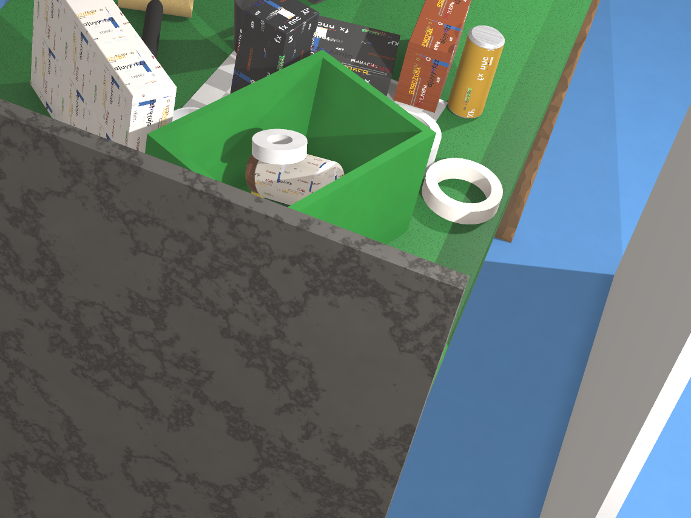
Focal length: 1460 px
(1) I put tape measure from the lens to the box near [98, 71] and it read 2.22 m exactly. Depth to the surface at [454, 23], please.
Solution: 2.63 m
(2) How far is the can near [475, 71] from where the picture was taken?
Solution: 2.58 m
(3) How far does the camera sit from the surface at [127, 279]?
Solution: 1.8 m
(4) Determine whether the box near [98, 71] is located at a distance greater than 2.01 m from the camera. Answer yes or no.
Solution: yes
